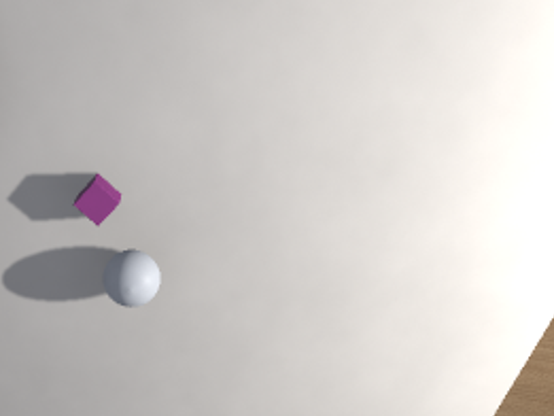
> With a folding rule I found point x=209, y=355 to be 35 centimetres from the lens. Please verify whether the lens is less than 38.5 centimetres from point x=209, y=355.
Yes.
